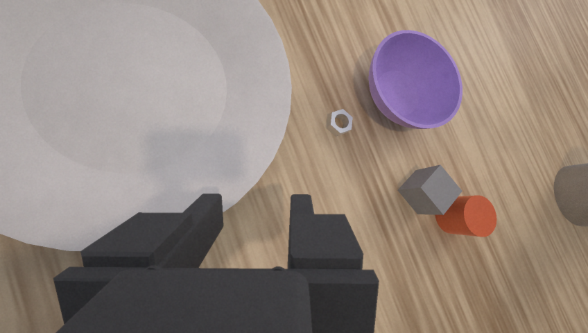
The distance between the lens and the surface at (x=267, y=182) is 7.9 in.
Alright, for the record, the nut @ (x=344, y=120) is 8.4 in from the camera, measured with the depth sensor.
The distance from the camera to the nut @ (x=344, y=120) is 8.4 in.
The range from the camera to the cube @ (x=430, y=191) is 7.7 in.
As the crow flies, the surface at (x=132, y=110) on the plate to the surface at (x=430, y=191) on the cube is 8.9 in.
